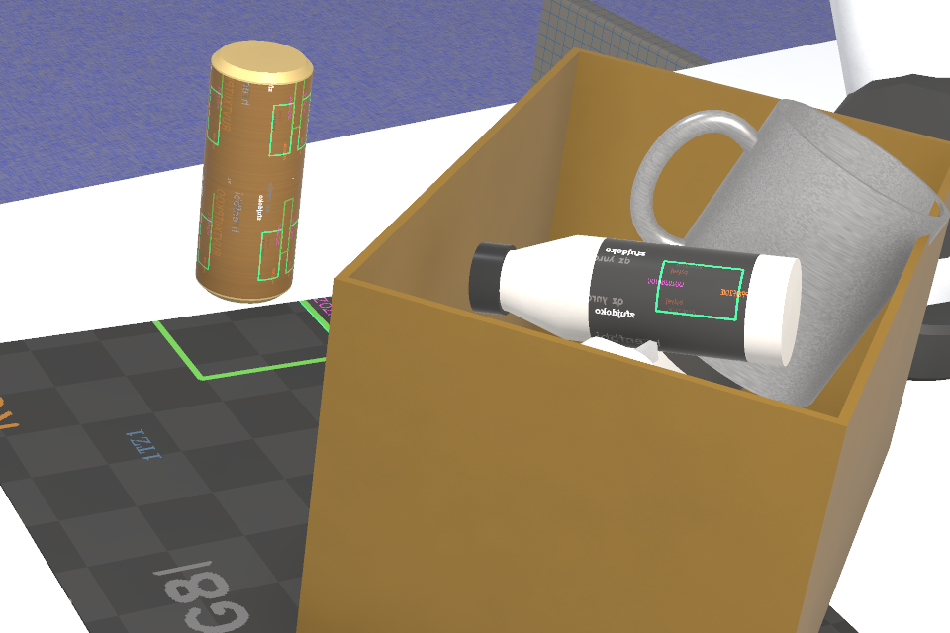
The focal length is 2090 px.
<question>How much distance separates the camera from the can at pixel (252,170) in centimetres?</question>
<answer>~108.7 centimetres.</answer>
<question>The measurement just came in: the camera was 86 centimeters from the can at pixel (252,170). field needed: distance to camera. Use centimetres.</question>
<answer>86 centimetres.</answer>
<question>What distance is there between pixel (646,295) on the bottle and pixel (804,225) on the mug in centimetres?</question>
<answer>~6.8 centimetres.</answer>
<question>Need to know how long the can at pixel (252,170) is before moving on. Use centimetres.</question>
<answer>~11.1 centimetres.</answer>
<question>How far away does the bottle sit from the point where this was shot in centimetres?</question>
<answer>~67.1 centimetres.</answer>
